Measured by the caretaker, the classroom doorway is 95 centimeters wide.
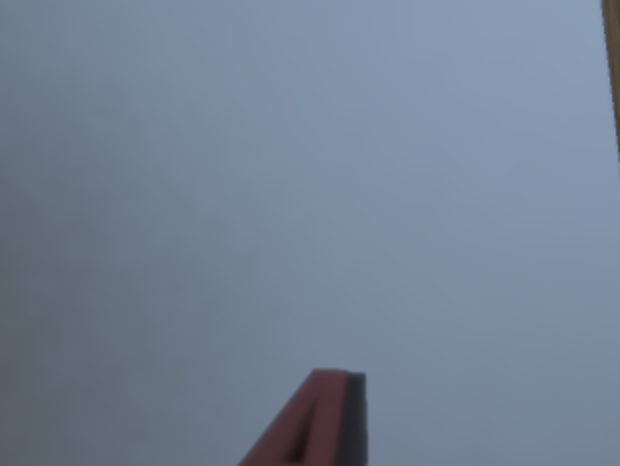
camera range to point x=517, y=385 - 53.6 centimeters
